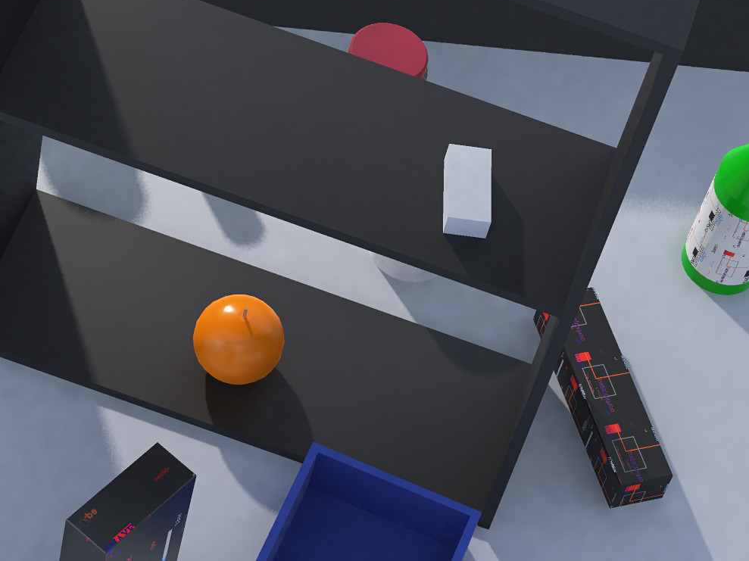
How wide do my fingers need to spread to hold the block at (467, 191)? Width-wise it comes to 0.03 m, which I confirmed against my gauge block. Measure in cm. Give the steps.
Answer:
True span = 3.0 cm (as stated)
No estimate is needed, so the answer is 3.0 cm.
